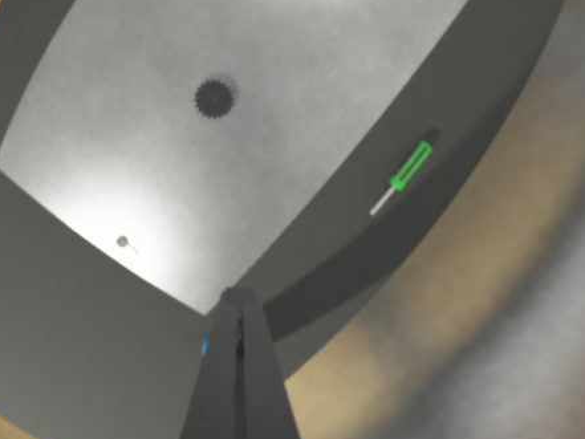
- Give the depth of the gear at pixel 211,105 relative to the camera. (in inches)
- roughly 15 inches
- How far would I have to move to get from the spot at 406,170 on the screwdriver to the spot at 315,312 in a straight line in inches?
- roughly 10.1 inches
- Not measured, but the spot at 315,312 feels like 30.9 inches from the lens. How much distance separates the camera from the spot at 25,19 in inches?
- roughly 11.7 inches
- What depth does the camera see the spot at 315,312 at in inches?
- roughly 21 inches
